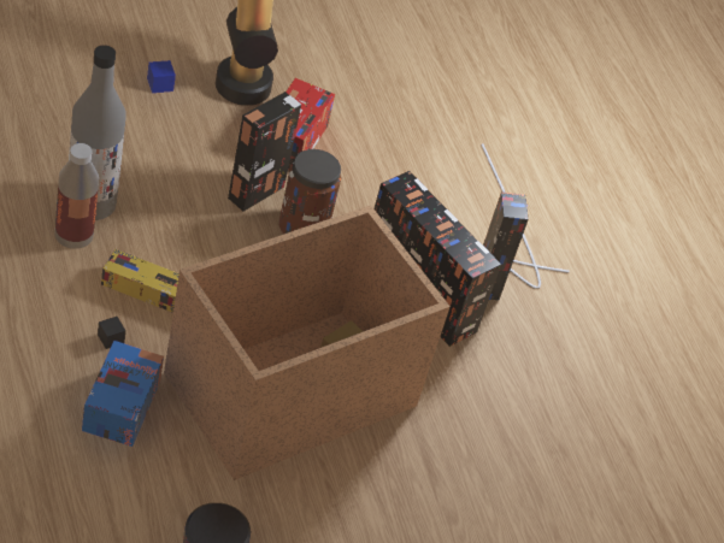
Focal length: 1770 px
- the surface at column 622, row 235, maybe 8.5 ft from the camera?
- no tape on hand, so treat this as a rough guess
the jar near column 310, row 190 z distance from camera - 8.5 ft
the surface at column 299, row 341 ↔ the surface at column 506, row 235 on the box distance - 1.1 ft
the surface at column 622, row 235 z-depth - 9.2 ft
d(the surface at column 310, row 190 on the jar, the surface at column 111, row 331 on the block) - 1.2 ft
